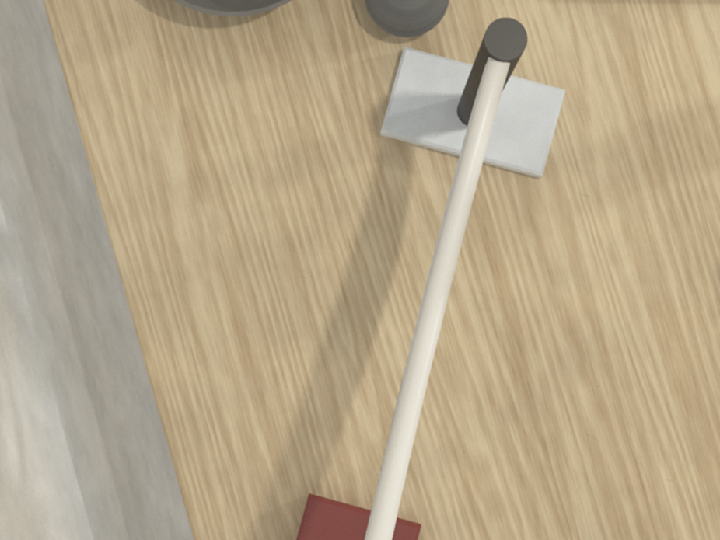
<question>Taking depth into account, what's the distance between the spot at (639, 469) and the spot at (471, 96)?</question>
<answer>28.2 cm</answer>
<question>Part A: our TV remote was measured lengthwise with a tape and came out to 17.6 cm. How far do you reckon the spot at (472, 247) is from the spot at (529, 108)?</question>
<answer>10 cm</answer>
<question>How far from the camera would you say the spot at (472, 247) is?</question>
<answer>92 cm</answer>
